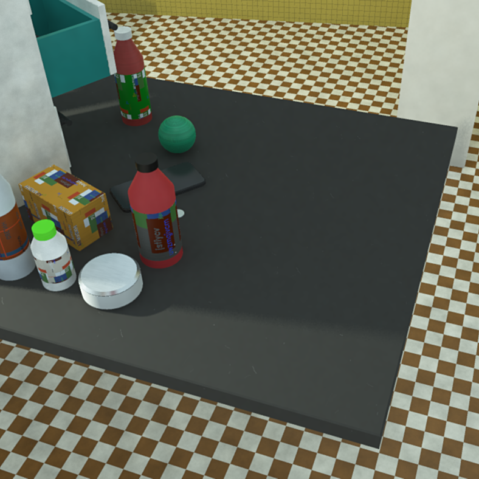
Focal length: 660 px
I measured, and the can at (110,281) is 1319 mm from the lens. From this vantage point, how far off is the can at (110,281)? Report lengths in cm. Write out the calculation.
Distance from the camera ≈ 131.9 cm (from the question)
No estimate is needed, so the answer is 131.9 cm.
